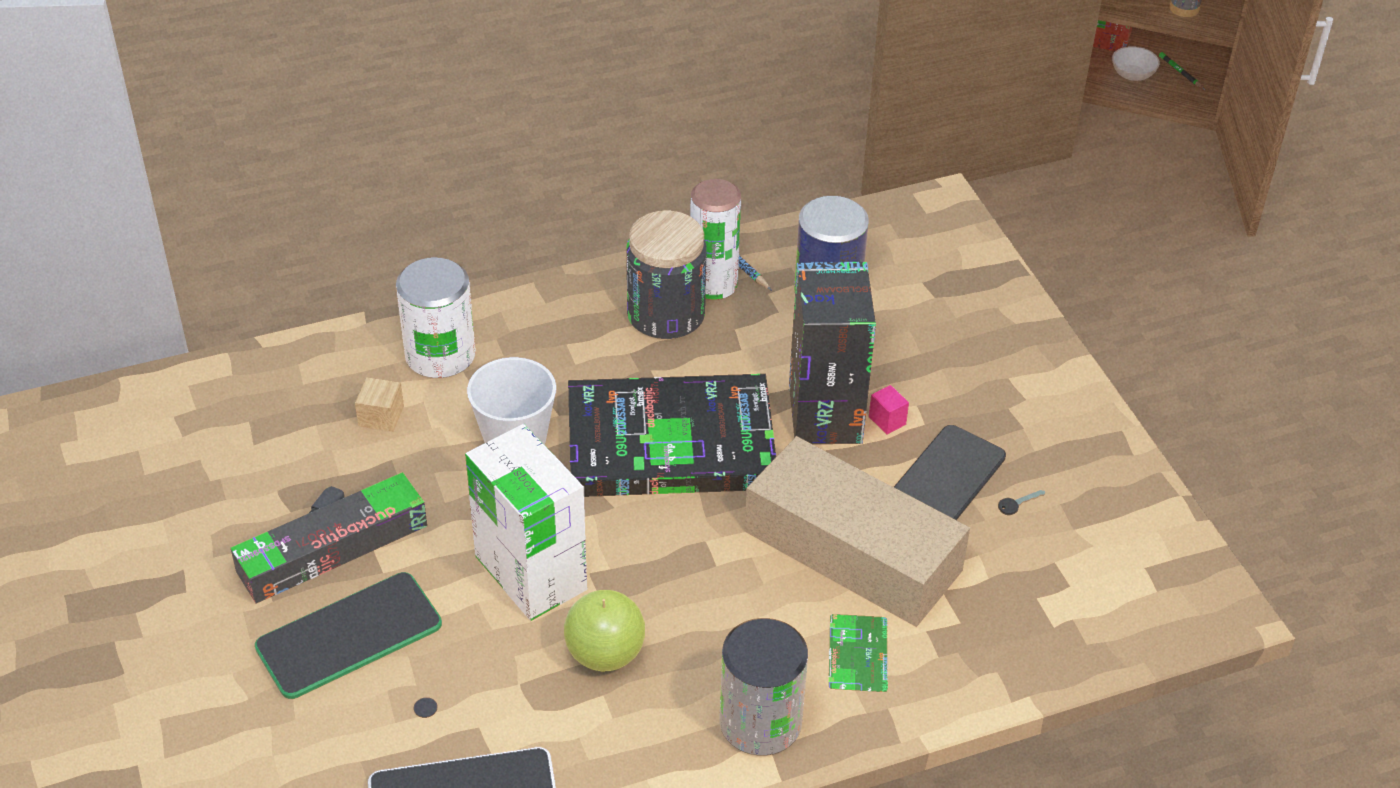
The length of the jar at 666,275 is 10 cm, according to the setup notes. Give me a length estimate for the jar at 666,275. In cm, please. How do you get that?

True size = 10.0 cm (given)
So the length is 10.0 cm.
